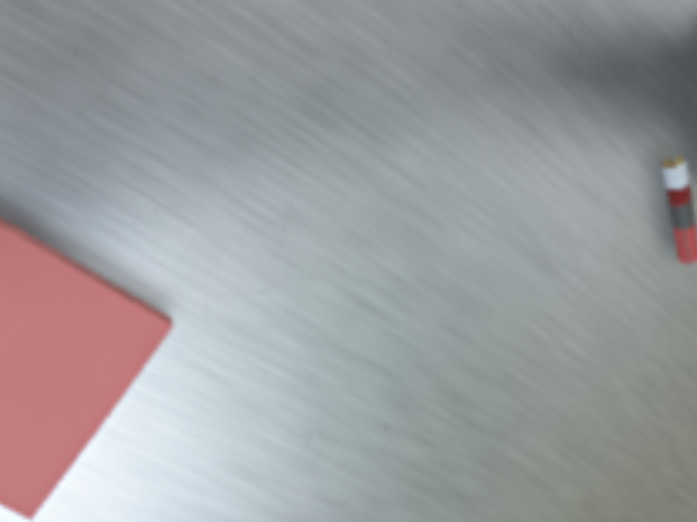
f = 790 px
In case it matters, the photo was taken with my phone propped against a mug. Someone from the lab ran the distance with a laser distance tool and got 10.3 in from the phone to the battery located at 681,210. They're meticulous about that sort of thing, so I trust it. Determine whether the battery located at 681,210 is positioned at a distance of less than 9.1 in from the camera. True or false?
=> False.
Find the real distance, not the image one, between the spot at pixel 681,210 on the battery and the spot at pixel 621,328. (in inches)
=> About 1.8 in.
